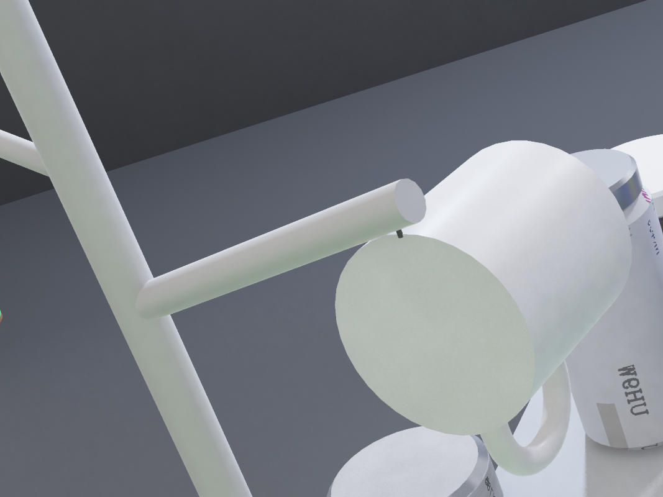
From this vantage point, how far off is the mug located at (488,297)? ~0.434 metres.
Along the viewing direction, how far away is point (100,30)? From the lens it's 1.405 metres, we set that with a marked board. 1.405 metres.
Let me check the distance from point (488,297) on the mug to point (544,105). ~0.796 metres.
